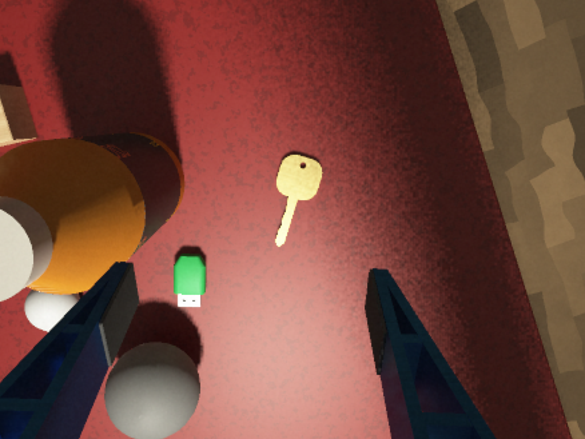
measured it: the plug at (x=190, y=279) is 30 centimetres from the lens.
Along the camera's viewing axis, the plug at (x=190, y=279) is 30 centimetres out.
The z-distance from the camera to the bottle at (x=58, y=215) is 15.8 centimetres.
